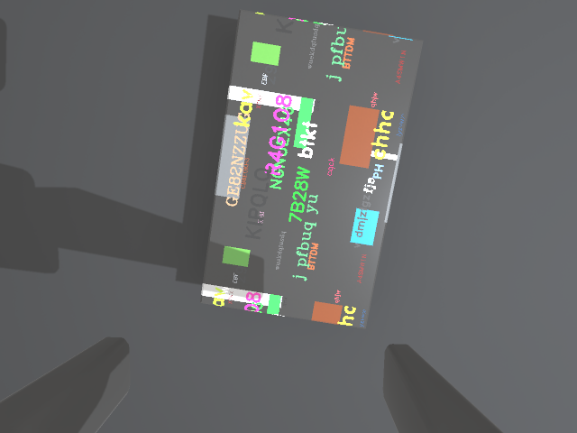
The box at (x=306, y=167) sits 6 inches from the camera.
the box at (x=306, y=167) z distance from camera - 6 inches
